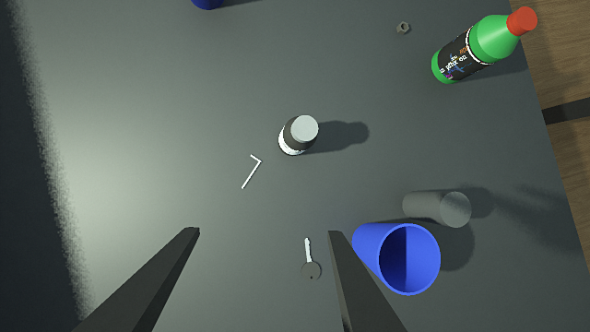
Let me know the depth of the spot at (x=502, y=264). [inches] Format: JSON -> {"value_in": 17.9}
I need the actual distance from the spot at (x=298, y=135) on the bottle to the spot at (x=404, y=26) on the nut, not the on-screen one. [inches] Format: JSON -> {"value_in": 11.6}
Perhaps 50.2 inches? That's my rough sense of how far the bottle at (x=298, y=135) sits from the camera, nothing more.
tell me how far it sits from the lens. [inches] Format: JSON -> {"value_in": 12.4}
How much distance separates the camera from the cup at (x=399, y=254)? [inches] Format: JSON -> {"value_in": 15.1}
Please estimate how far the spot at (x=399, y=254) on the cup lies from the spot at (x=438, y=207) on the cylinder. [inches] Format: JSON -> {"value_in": 3.4}
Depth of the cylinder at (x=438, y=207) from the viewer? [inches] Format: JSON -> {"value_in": 13.8}
